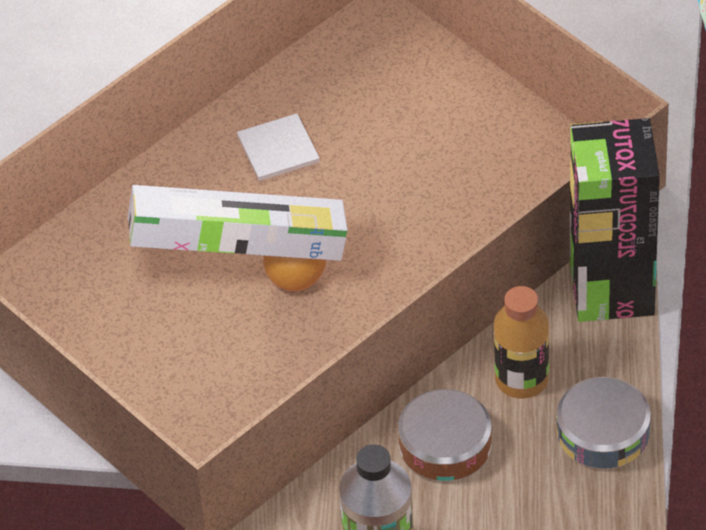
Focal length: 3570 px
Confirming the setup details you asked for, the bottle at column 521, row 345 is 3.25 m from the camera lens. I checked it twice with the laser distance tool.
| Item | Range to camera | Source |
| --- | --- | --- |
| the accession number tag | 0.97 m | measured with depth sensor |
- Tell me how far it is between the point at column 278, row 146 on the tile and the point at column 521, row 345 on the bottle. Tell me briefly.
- I get 0.39 m.
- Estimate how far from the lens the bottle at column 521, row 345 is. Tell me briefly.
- Depth: 3.25 m.
